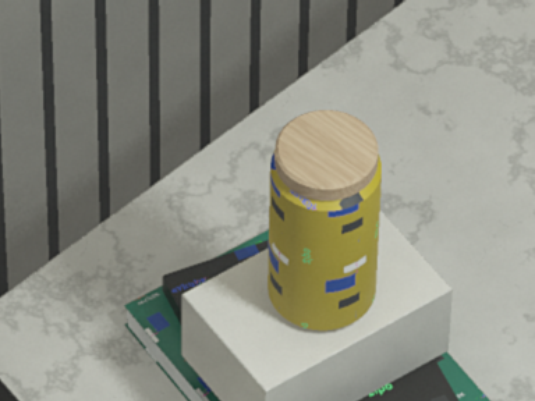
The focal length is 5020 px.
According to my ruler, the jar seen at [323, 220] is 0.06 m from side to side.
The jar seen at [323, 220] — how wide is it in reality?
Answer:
0.06 m
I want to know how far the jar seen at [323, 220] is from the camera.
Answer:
2.75 m
